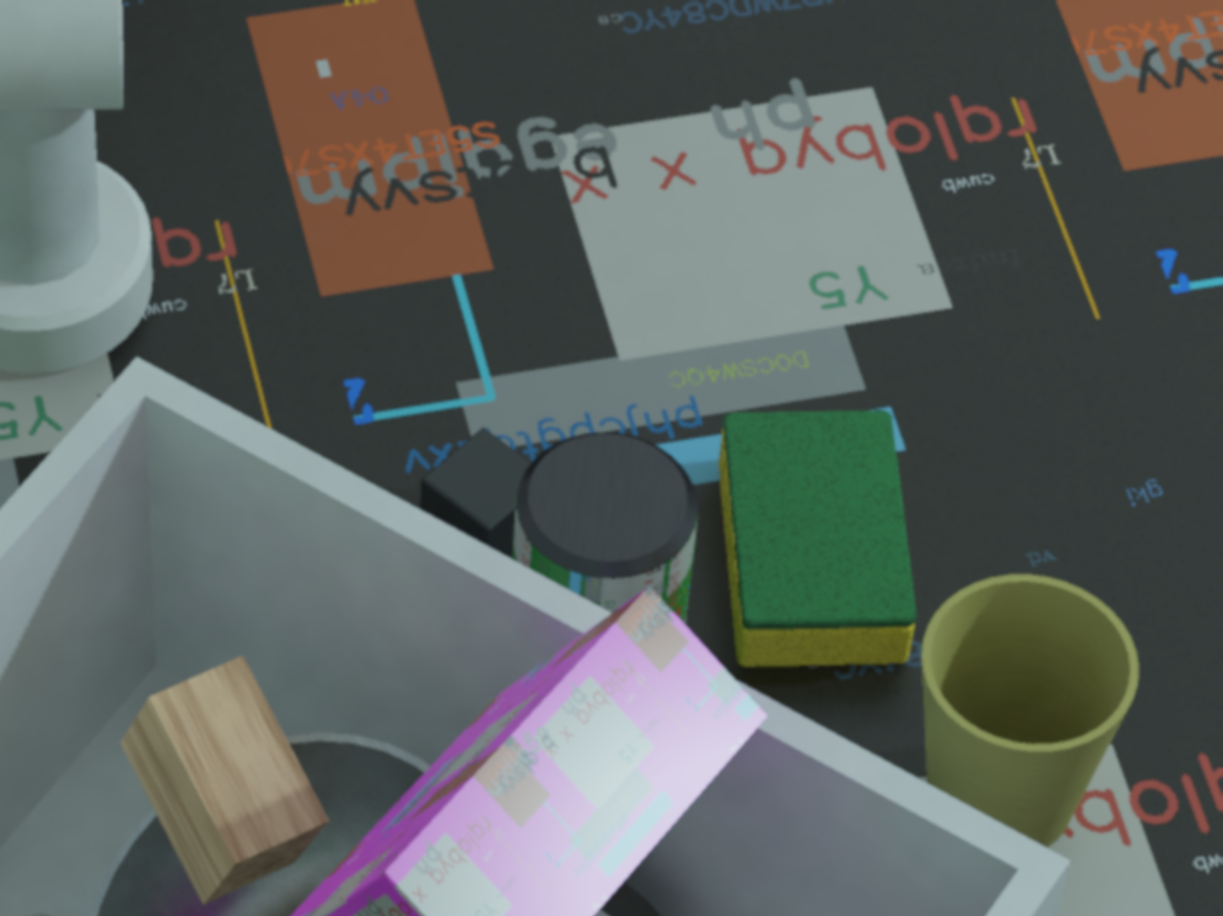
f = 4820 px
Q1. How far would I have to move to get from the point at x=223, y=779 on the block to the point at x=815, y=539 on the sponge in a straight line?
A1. 0.32 metres

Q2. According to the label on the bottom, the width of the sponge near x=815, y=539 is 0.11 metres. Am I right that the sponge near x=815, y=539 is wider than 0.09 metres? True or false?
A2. true

